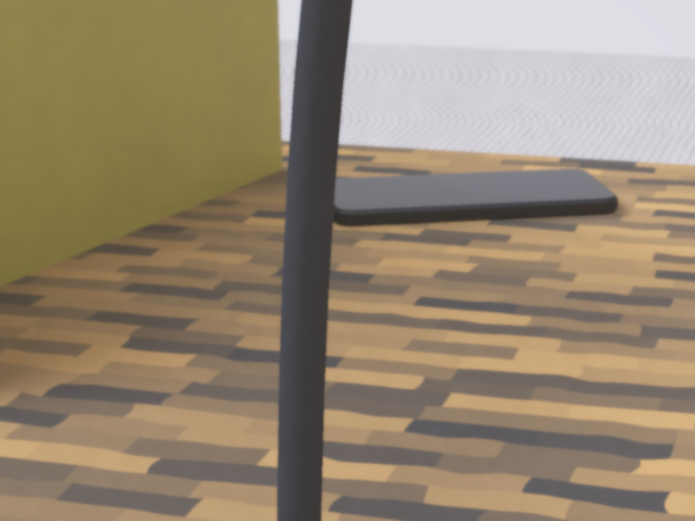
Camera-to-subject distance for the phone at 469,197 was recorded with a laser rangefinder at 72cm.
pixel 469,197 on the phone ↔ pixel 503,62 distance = 388.1cm
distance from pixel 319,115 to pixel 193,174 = 49.4cm
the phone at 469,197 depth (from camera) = 72cm
